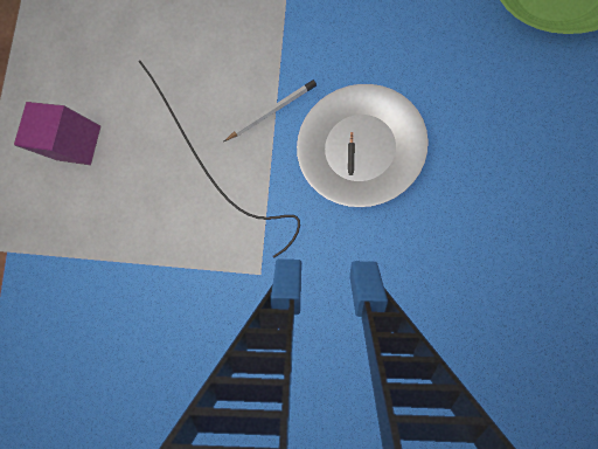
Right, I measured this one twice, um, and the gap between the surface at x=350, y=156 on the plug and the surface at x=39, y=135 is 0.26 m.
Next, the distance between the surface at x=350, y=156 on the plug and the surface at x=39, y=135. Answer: 0.26 m.
